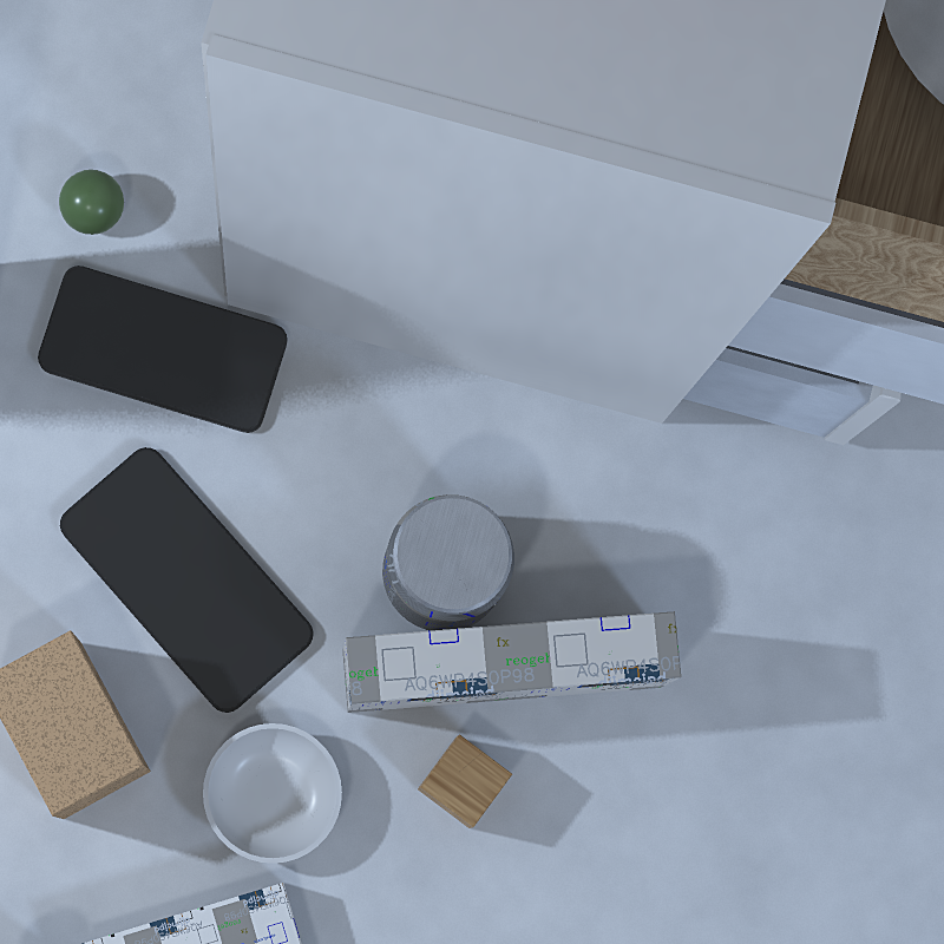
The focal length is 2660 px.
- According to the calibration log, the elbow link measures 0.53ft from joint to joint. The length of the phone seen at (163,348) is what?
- 0.5ft
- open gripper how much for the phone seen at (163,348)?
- 0.2ft
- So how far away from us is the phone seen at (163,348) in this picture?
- 5.3ft
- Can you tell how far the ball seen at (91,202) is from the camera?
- 5.3ft
